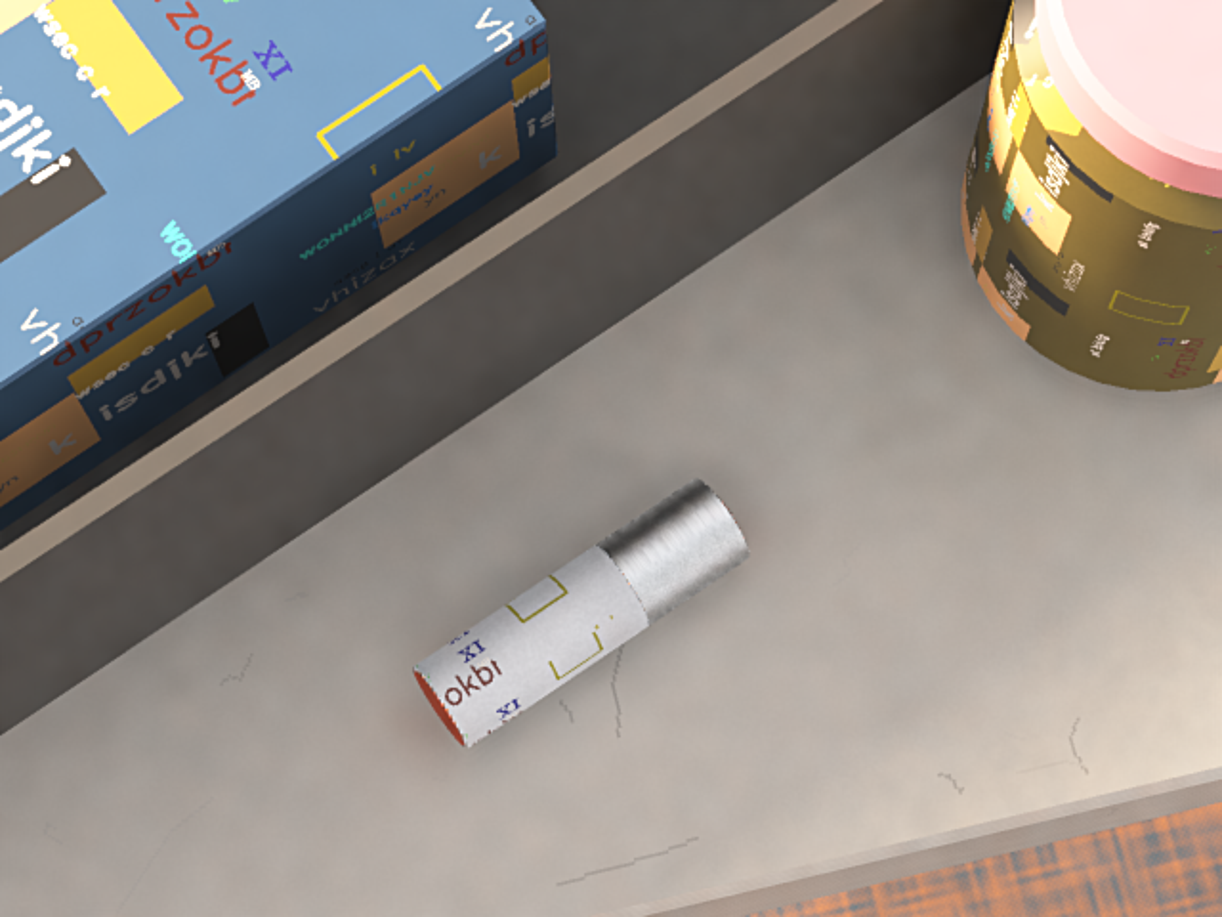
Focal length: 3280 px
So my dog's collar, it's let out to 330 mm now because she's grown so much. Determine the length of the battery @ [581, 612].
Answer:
About 66 mm.
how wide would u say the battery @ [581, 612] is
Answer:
About 18 mm.
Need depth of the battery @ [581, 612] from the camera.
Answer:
About 606 mm.
